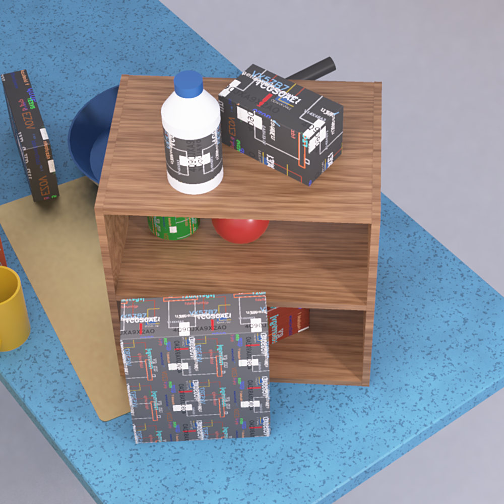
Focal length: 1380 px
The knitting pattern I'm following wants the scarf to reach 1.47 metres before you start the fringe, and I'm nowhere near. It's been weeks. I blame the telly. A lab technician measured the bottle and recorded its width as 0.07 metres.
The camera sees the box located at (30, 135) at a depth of 2.17 metres.
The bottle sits 1.67 metres from the camera.
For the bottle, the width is 0.07 metres.
